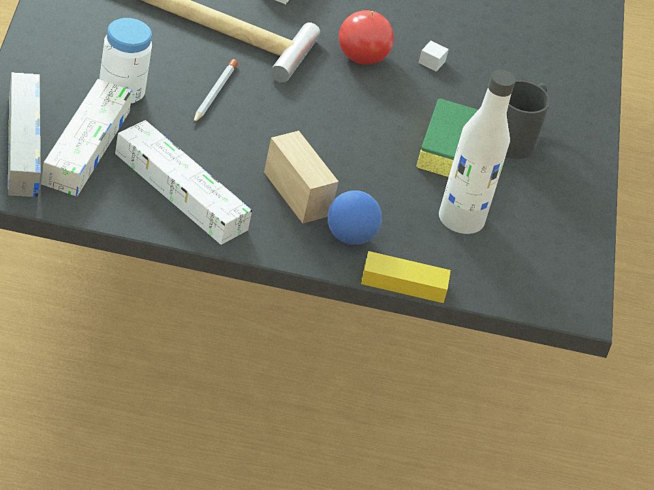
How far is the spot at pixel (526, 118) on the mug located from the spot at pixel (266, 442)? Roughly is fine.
0.7 m
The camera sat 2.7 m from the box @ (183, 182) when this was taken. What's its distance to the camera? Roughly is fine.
2.7 m
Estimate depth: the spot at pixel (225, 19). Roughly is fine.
3 m
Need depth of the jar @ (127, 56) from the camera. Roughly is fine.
2.8 m
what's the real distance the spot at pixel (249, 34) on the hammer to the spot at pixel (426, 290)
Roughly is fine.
0.5 m
